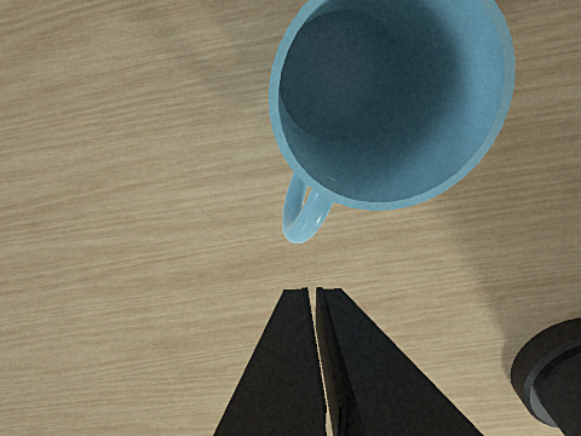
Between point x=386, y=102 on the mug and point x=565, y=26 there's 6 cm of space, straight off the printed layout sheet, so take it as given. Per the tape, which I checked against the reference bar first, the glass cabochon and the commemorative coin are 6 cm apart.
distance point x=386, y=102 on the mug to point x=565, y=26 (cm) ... 6
